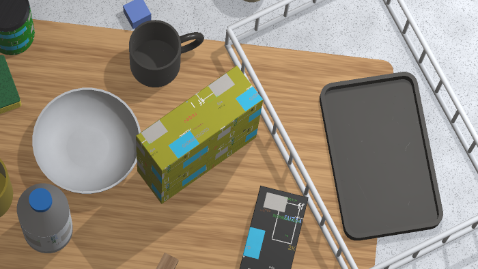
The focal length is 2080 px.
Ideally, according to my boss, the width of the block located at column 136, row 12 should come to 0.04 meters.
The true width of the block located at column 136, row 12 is 0.03 meters.
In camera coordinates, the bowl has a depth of 2.93 meters.
